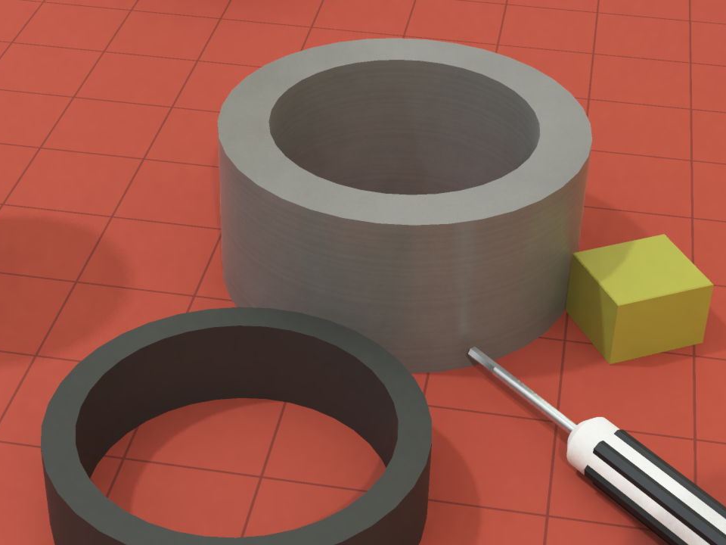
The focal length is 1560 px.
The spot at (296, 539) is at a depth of 34 cm.
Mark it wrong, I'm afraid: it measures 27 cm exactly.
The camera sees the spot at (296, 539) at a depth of 27 cm.
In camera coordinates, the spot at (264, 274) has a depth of 34 cm.
